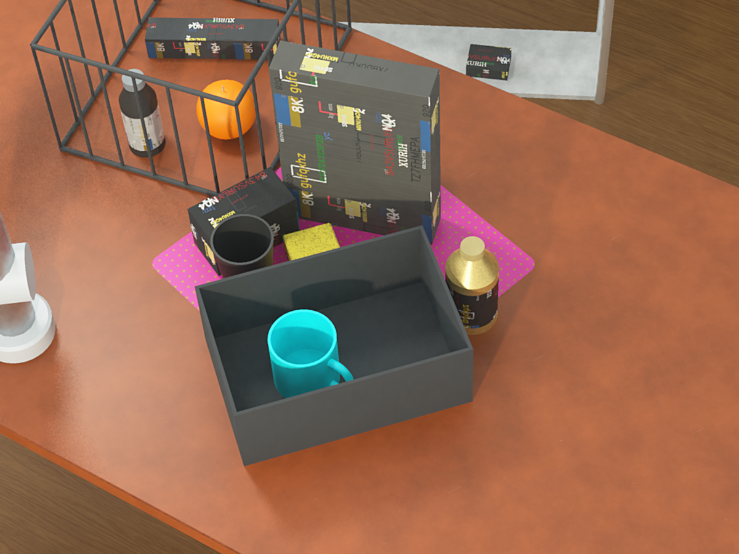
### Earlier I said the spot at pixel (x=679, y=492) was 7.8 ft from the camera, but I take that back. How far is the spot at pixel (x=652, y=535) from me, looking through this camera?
about 7 ft

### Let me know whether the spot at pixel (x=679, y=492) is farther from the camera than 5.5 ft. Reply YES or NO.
YES

